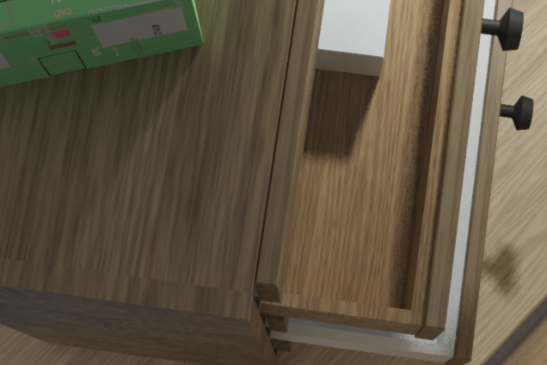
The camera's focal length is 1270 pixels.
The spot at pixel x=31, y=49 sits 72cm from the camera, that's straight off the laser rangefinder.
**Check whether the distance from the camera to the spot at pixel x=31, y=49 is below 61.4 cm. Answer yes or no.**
No

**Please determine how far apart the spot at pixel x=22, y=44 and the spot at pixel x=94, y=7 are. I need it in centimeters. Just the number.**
5.1

